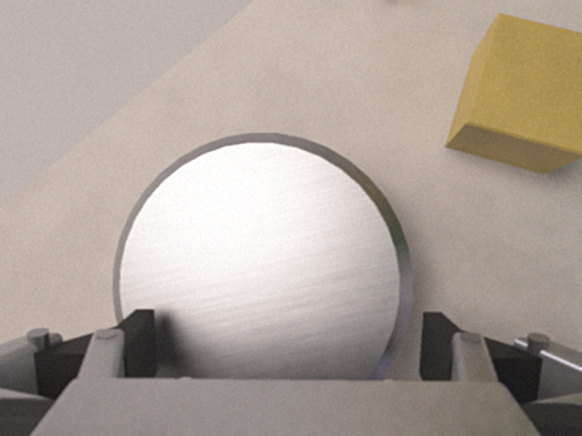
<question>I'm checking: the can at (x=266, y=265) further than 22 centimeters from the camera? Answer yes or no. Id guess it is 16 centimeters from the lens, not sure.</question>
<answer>no</answer>
